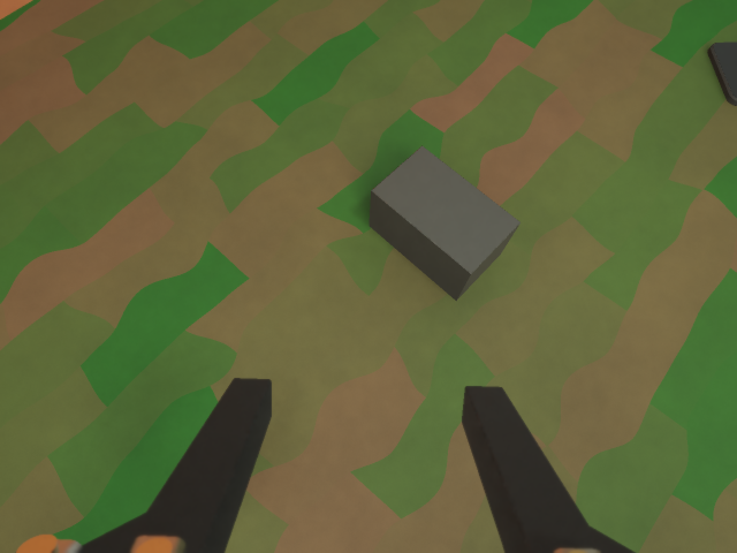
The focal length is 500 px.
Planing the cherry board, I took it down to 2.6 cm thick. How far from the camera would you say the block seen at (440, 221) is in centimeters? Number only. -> 36.3
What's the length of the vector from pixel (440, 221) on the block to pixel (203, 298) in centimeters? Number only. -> 19.4
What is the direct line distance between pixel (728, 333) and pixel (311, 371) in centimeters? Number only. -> 32.9
